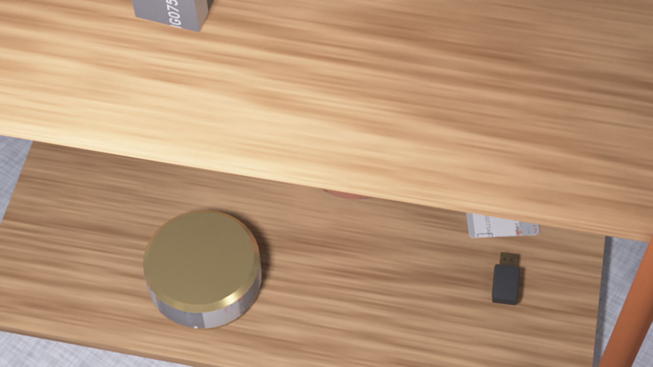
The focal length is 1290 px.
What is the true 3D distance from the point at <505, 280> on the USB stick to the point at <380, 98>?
Roughly 0.29 m.
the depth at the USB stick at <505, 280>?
Roughly 0.96 m.
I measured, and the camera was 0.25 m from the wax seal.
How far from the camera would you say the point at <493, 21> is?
Roughly 0.75 m.
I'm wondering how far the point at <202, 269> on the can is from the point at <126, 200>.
Roughly 0.11 m.
